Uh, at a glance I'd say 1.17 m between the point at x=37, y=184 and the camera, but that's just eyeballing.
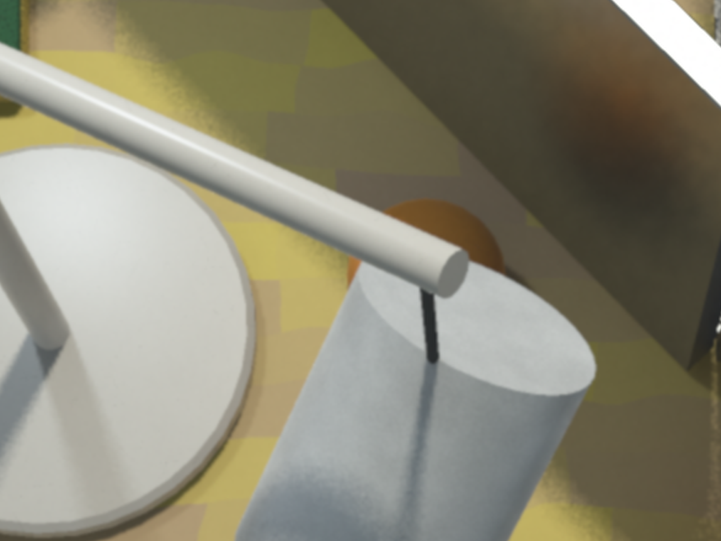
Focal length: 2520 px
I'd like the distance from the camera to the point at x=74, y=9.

1.02 m

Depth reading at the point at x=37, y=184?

0.98 m

